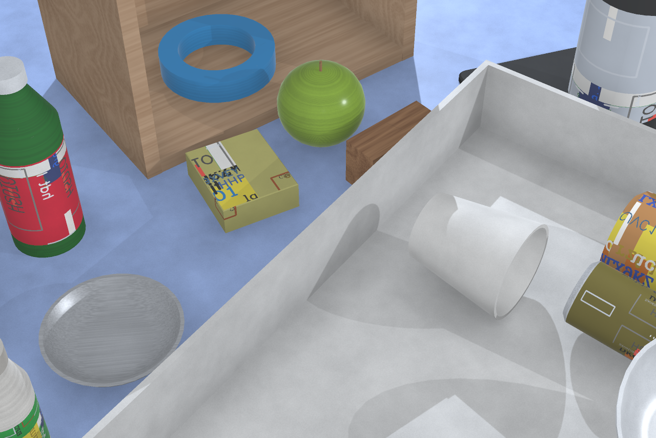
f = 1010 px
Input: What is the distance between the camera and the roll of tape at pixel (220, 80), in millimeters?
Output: 954mm
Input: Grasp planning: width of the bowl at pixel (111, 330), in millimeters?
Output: 109mm
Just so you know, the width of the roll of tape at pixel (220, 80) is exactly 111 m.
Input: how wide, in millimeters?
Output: It looks closer to 111mm, so I'd double-check that 111 m.
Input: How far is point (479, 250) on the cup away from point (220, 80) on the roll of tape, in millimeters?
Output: 332mm
